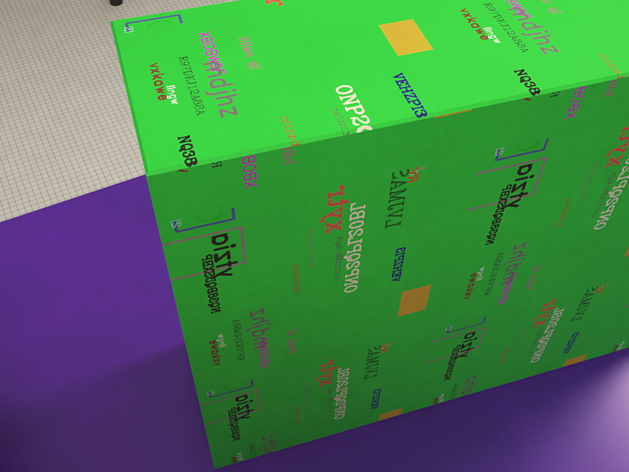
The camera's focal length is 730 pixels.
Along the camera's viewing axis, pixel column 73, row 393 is 31 cm out.
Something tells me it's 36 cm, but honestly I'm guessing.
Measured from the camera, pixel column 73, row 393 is 31 cm away.
